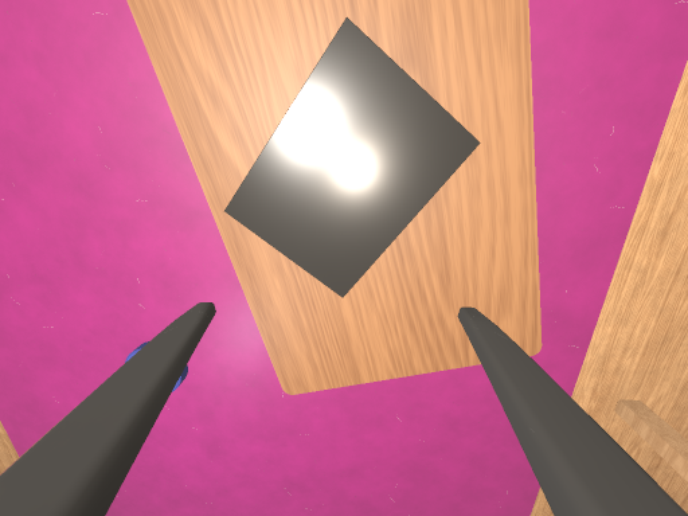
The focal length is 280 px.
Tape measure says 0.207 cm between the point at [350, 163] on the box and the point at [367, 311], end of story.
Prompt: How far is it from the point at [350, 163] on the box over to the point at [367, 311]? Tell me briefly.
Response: That 0.207 cm doesn't fit this picture. I'd estimate 0.207 m.

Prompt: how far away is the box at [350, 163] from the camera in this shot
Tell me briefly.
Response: About 0.31 m.

